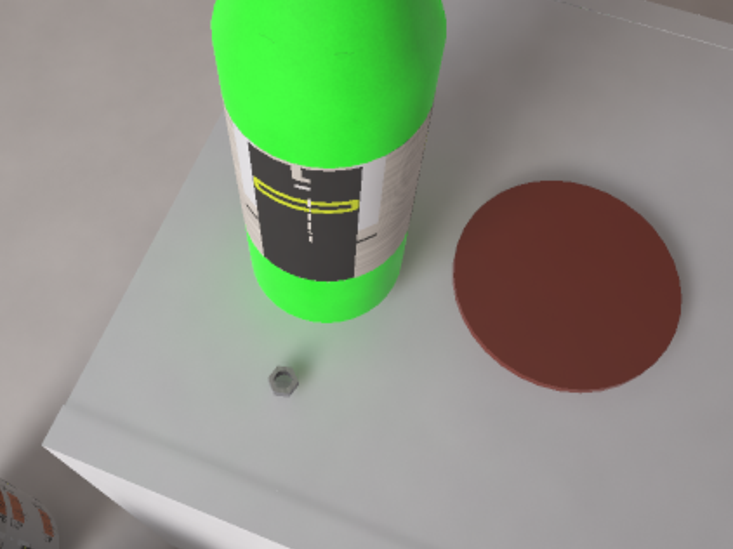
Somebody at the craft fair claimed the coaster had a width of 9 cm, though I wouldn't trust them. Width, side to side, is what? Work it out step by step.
Depth ≈ 32.3 cm
Edge pixels: (463, 235), (671, 339)
Size in pixels = √((671 - 463)² + (339 - 235)²) = 233 px
Focal length ≈ 840 px
Physical size = depth × size in pixels / focal length = 32.3 × 233 / 840 = 9.0 cm
